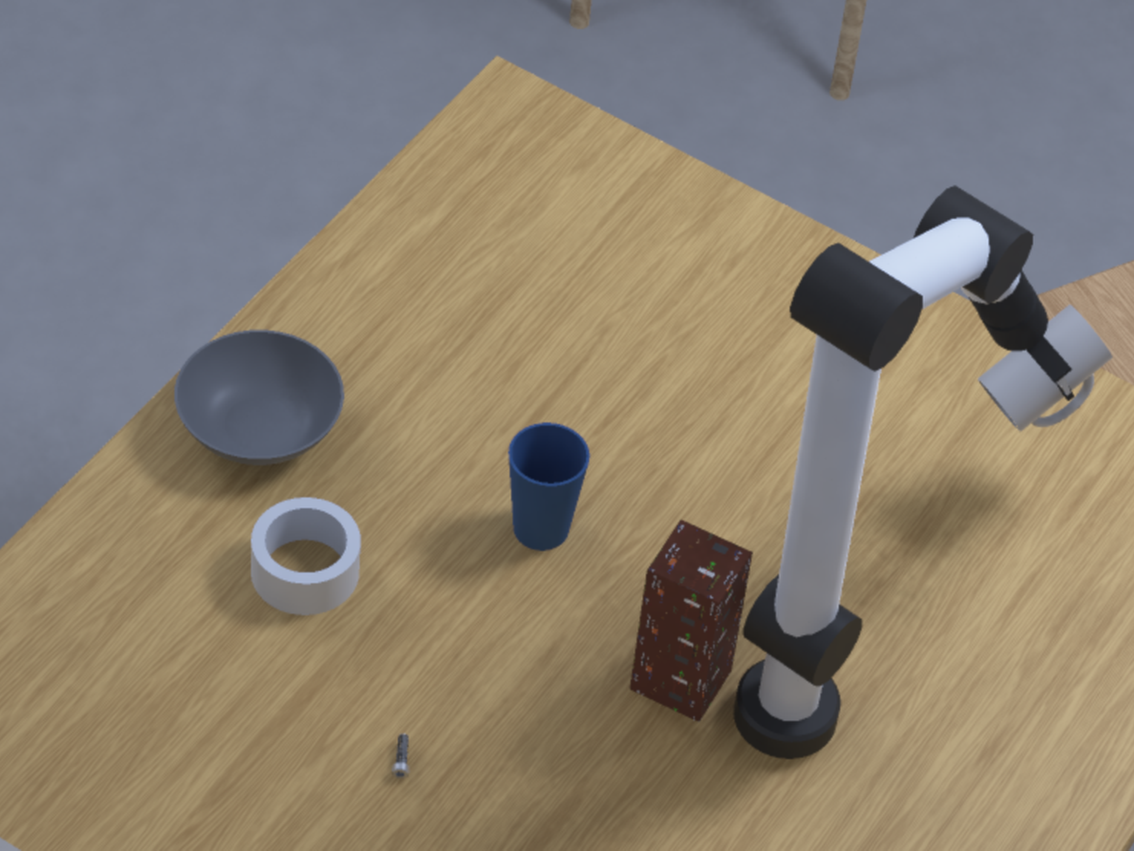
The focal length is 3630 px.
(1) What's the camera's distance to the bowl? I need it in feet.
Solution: ~11.6 ft
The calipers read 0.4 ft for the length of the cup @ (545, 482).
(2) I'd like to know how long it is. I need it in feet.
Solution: 0.4 ft
